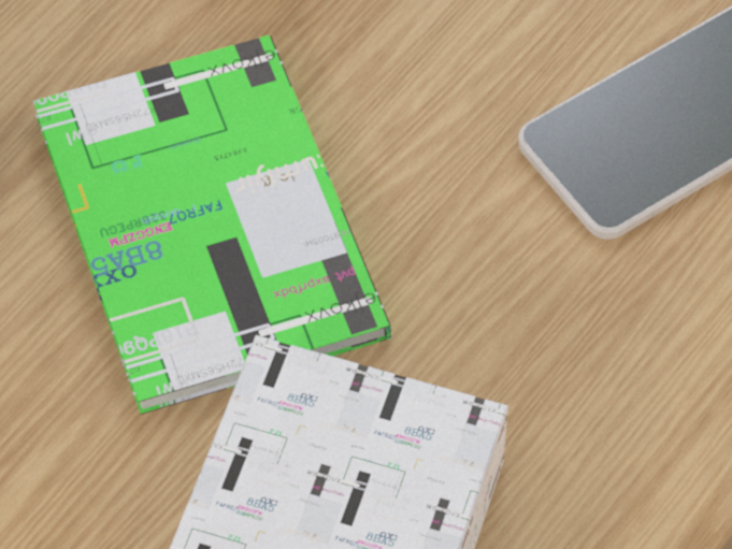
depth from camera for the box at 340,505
around 1092 mm
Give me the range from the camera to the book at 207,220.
around 1215 mm
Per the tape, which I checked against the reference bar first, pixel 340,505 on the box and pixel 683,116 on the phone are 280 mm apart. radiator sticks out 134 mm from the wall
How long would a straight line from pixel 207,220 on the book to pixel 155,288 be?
around 42 mm
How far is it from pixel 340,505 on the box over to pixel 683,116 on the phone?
280 mm
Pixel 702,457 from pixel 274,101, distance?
around 263 mm
